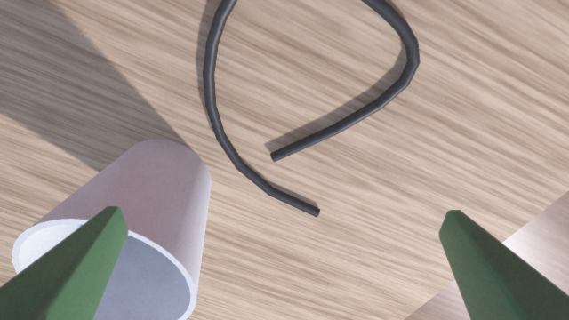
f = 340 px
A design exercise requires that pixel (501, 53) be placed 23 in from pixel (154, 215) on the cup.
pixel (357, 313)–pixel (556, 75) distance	9.5 in
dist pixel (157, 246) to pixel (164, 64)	4 in
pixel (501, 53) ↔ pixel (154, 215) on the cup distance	7.6 in
